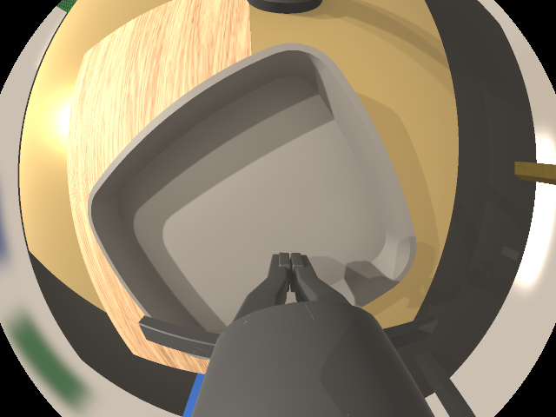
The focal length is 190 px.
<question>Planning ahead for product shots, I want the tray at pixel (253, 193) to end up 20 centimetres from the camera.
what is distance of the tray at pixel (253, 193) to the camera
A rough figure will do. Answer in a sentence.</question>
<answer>The tray at pixel (253, 193) has a depth from the camera of 15 centimetres.</answer>
